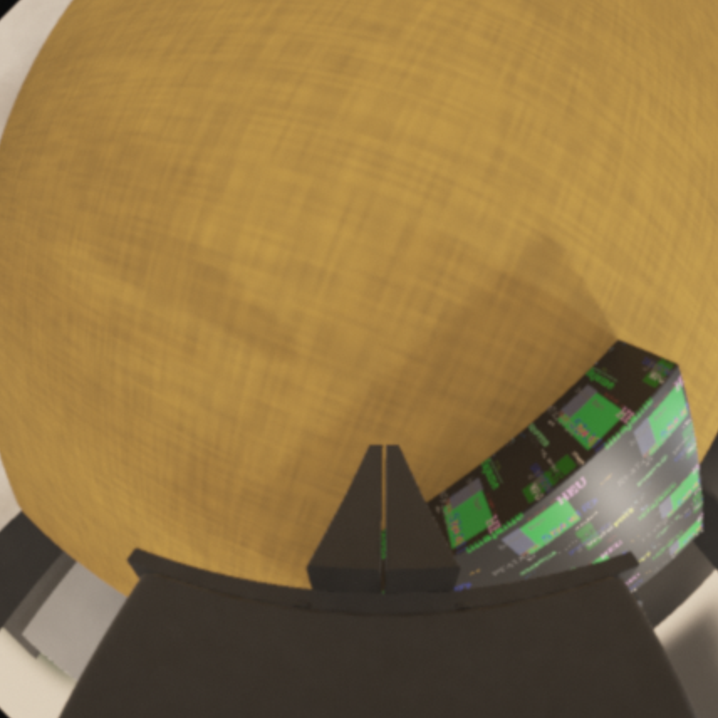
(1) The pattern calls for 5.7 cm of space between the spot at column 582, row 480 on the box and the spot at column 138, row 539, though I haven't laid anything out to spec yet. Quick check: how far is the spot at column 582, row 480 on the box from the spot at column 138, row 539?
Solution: About 36.3 cm apart.
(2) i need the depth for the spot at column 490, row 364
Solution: I'd estimate 15.3 cm.
